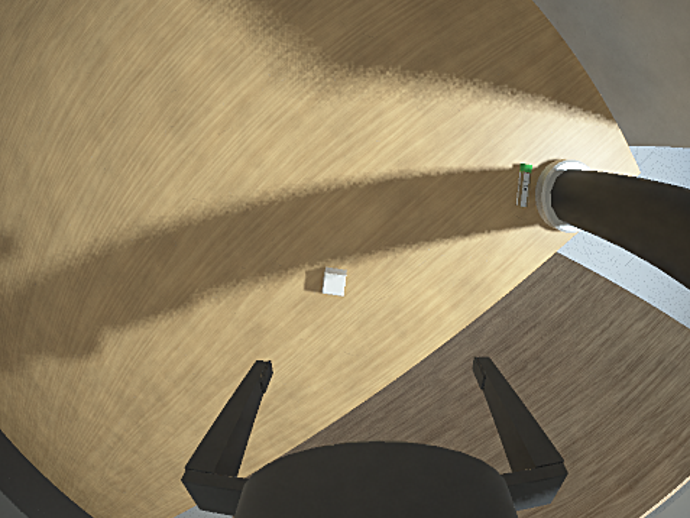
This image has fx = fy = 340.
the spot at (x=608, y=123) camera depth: 32.3 cm.
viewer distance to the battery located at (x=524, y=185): 34.2 cm.
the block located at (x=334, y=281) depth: 37.2 cm.
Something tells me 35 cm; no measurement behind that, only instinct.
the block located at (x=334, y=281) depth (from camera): 37.2 cm.
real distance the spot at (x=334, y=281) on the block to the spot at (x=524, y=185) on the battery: 24.1 cm.
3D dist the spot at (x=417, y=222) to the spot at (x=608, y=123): 29.4 cm.
